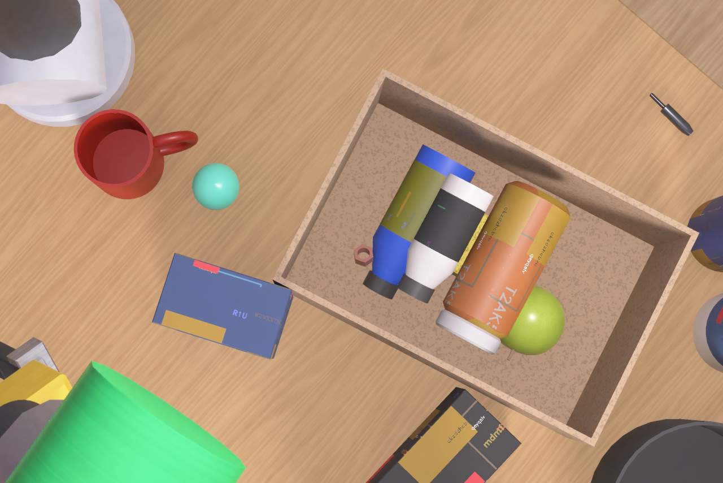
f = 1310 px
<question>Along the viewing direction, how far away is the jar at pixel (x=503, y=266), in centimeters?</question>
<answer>109</answer>
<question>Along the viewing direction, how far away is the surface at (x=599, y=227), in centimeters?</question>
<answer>121.7</answer>
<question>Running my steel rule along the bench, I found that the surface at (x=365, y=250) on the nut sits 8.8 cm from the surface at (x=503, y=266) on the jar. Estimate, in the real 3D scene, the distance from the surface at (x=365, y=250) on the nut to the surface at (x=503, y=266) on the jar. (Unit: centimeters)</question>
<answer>8.8</answer>
